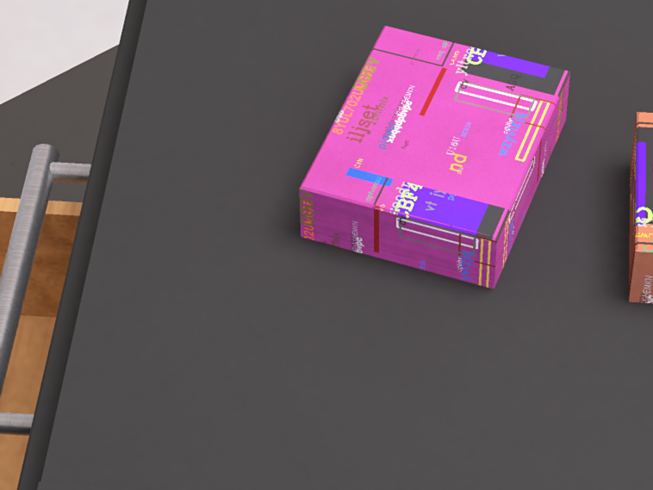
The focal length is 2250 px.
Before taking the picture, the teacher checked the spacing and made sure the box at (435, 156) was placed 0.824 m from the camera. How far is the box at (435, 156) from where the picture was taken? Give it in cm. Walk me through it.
Depth = 82.4 cm (your figure)
So the depth is 82.4 cm.
